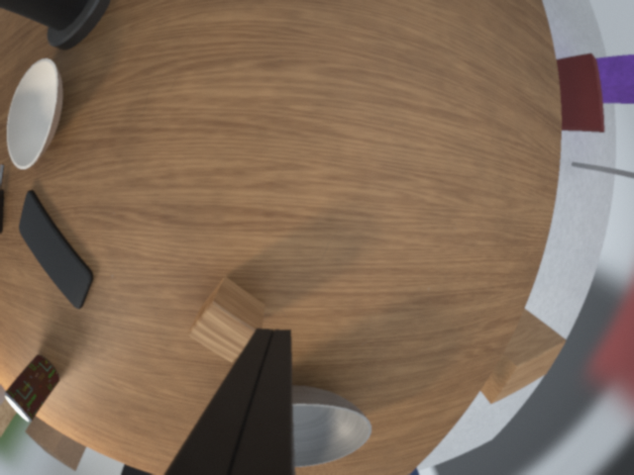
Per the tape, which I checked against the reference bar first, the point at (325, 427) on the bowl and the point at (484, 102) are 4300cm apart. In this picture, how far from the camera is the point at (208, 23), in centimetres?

13.4cm

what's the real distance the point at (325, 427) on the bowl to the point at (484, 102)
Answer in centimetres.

About 42.9cm, going by the photo. Is 4300cm a typo?

